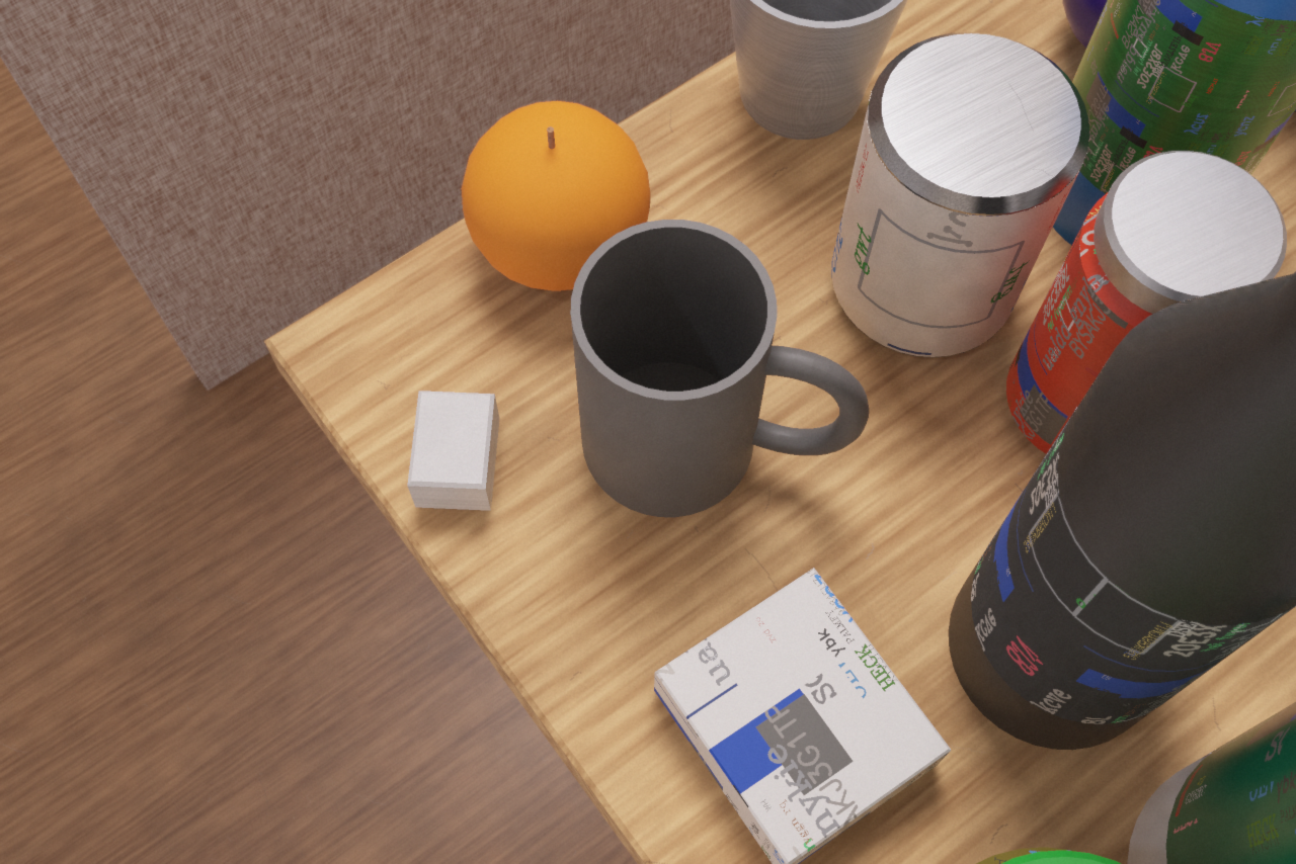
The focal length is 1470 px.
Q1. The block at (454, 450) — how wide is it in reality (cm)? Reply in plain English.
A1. My estimate is 3 cm.

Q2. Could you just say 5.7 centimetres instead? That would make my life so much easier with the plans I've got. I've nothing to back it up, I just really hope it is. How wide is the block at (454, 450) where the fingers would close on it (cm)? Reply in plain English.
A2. Around 3 cm across.

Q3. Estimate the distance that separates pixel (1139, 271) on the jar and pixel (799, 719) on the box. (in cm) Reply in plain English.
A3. My estimate is 18 cm.

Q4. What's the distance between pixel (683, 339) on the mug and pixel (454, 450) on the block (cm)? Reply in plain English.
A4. ~9.5 cm

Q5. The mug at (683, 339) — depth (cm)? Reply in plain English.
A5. It's roughly 54.8 cm from the lens.

